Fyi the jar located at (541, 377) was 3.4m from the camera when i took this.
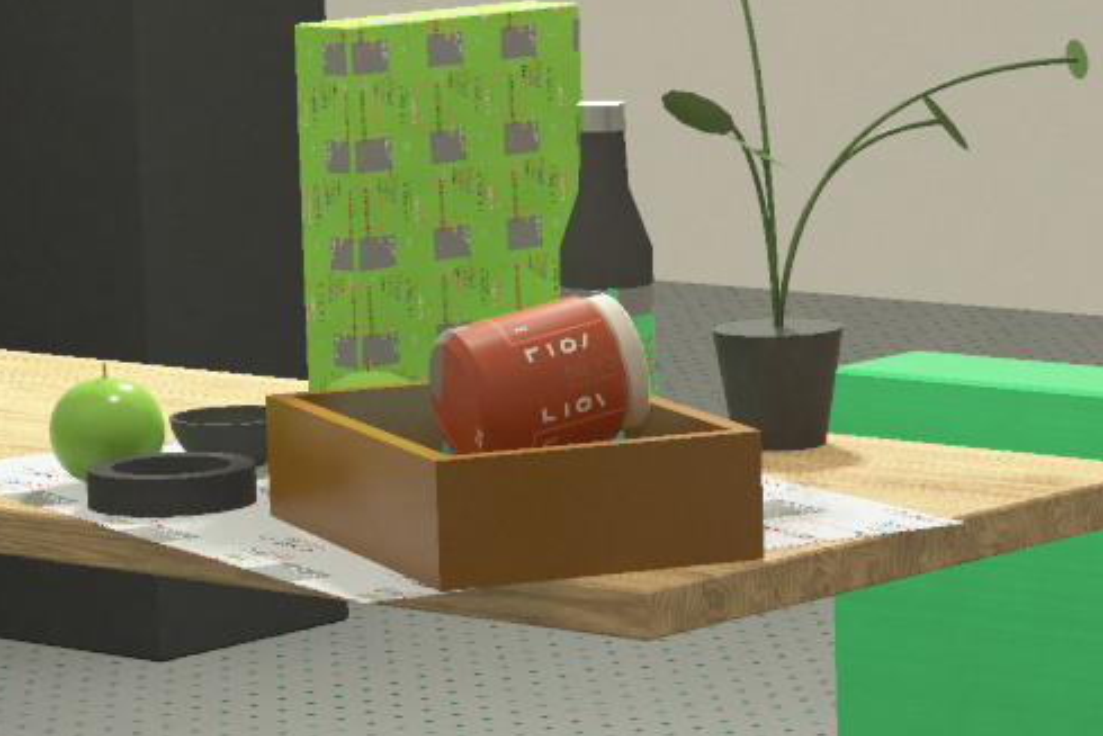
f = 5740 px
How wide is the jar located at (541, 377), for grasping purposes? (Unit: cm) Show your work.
Distance ≈ 340.0 cm (given)
Opposite edges: (521, 311), (555, 444)
Size in pixels = √((555 - 521)² + (444 - 311)²) = 137 px
Actual size = distance · size in pixels / focal length = 340.0 · 137 / 5740 = 8.1 cm
